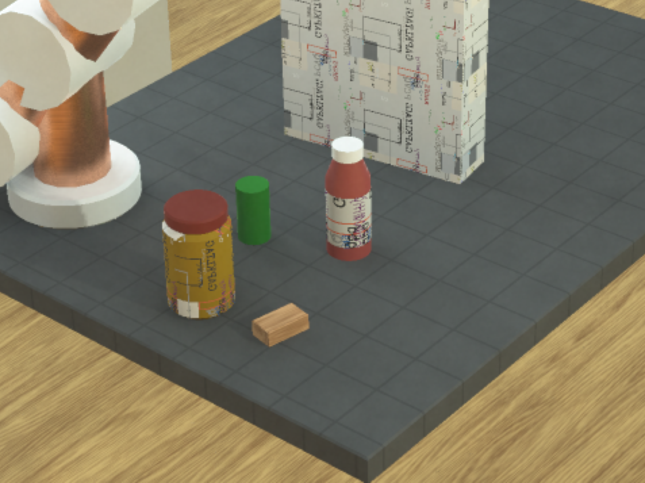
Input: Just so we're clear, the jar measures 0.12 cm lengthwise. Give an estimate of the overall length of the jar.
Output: I think there's been a mix-up: it looks like 0.12 m, not 0.12 cm.
